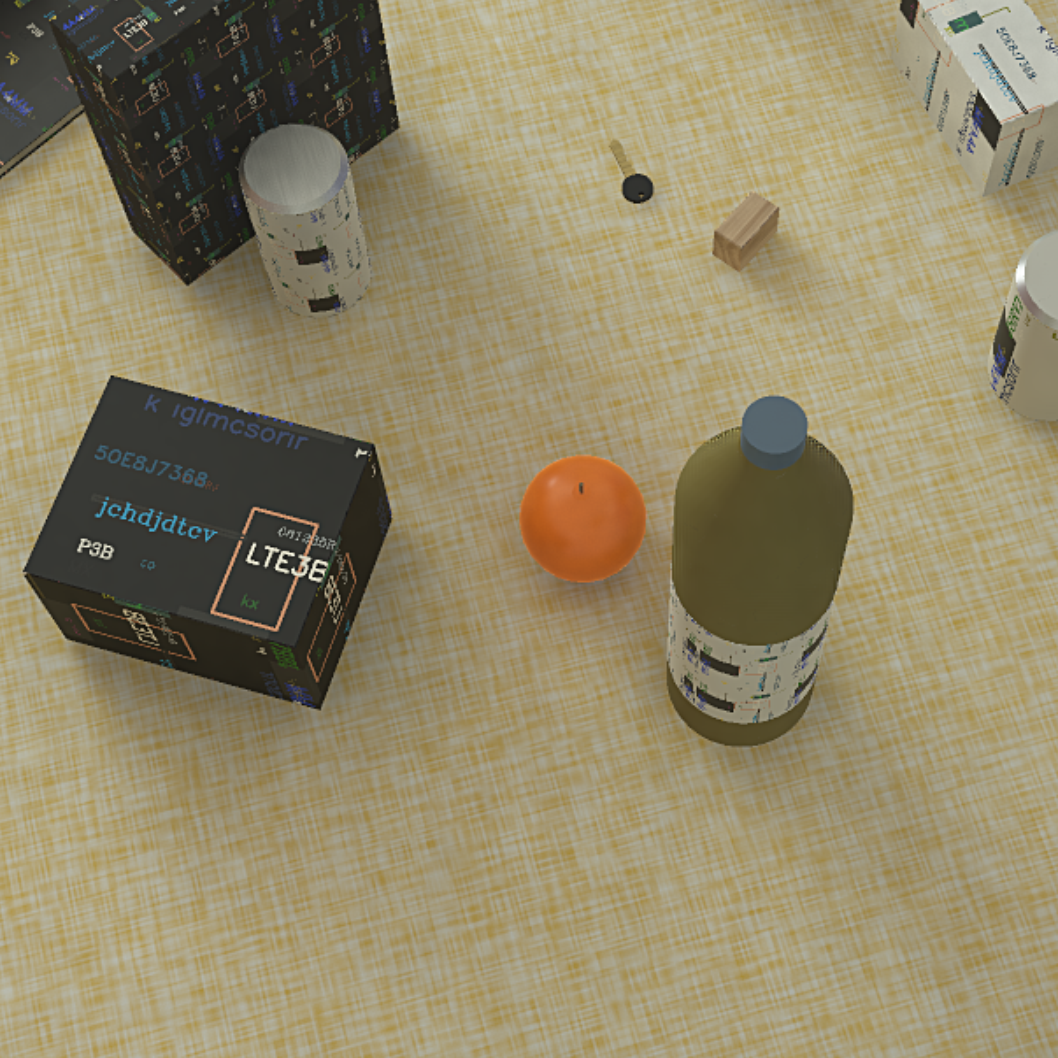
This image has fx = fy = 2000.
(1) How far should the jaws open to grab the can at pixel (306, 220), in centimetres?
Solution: ~6.4 cm
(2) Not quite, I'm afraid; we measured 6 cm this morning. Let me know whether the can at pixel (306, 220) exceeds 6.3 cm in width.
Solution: nope
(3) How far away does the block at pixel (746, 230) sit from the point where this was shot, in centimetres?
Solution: ~120.7 cm
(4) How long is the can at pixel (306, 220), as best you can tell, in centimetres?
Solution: ~11.9 cm
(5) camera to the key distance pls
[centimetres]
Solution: ~125 cm
